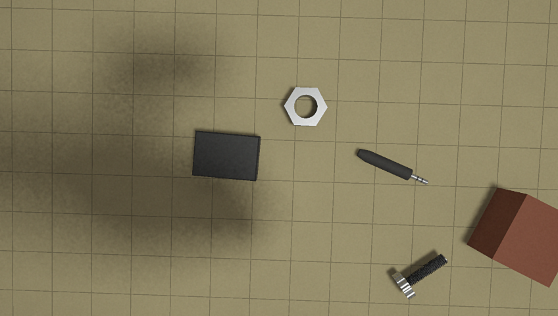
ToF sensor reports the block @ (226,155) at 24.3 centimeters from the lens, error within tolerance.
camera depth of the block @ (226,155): 24.3 centimeters
